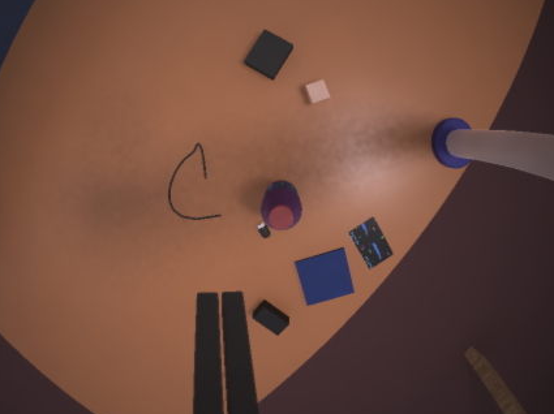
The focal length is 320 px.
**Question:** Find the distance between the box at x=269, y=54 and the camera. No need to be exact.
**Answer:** approximately 47 cm

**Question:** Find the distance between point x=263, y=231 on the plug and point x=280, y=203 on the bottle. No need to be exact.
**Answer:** approximately 15 cm

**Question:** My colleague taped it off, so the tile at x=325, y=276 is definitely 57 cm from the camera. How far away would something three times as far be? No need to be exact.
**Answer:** 171 cm

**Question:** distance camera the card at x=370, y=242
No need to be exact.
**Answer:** approximately 56 cm

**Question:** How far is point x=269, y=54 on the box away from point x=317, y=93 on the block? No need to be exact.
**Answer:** approximately 10 cm

